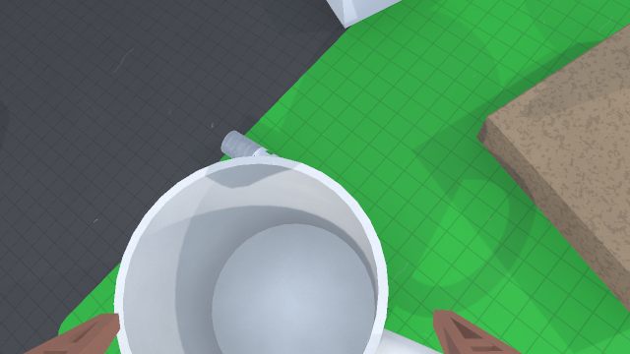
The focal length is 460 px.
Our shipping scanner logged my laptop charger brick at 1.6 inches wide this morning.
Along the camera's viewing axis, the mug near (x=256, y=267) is 9 inches out.
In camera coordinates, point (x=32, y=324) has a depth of 10 inches.
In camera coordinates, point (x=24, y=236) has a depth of 10 inches.
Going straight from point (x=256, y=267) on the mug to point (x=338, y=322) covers 2 inches.
